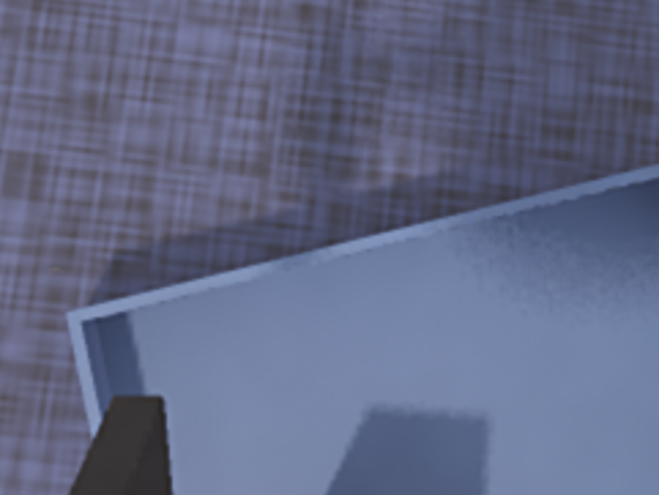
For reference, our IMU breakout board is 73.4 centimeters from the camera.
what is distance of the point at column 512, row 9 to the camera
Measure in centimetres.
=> About 22.1 centimeters.
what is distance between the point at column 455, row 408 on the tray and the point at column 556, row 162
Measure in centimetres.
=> About 6.4 centimeters.
